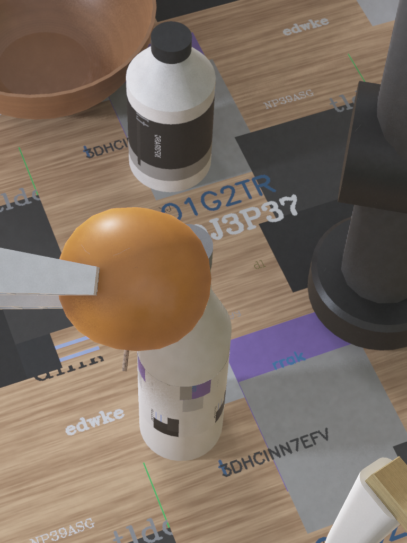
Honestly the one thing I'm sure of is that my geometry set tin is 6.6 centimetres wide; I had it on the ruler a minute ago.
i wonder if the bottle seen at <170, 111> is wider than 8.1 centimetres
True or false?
false

